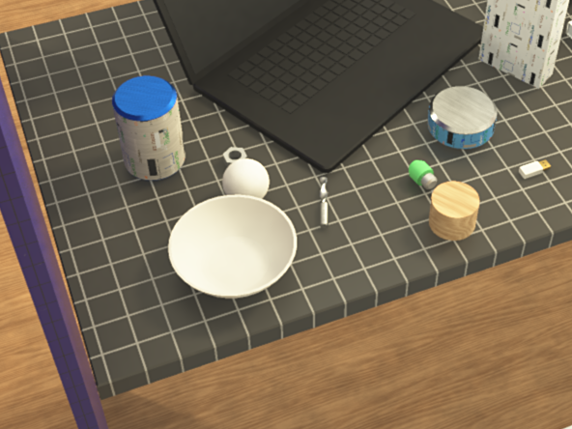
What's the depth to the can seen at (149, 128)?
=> About 1.18 m
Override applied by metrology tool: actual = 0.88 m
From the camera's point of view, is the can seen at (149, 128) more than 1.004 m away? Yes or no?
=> No
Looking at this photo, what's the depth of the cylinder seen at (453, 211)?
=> About 0.863 m
